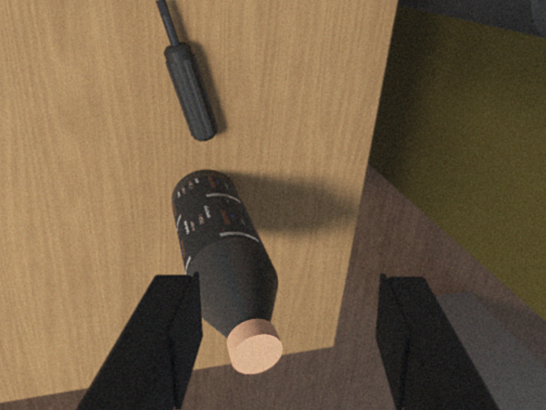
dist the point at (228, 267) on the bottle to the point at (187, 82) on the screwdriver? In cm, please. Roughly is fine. 15 cm.
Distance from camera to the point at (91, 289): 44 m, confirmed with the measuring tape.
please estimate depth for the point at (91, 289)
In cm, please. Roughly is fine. About 44 cm, going by the photo. Is 44 m a typo?
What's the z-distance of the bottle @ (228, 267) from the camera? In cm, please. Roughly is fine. 29 cm.
